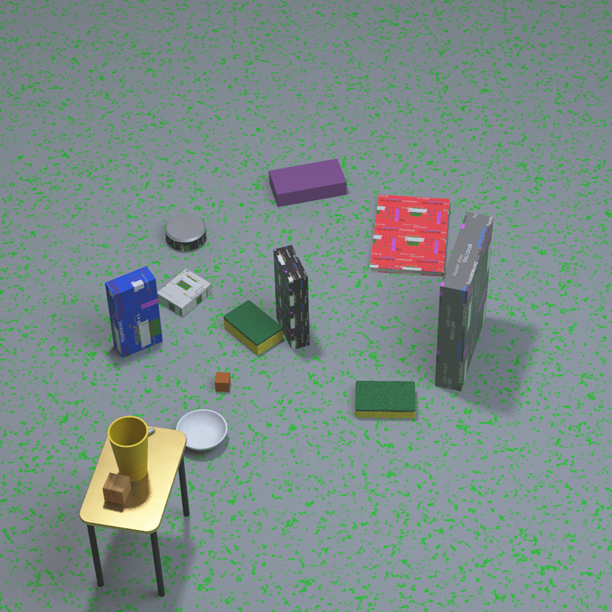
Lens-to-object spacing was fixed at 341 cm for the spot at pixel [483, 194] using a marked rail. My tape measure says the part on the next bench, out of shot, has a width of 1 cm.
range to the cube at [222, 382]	306 cm.
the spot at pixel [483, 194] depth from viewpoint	341 cm.
